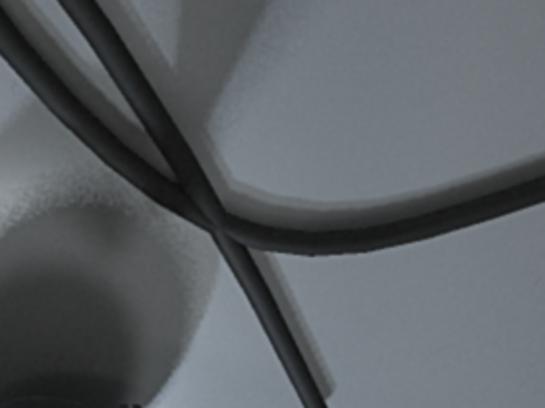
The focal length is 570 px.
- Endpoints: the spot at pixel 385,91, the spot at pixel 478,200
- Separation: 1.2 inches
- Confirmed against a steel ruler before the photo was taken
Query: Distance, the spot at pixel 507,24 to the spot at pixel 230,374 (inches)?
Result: 3.5 inches
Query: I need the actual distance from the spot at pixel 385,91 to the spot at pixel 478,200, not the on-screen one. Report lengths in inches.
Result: 1.2 inches
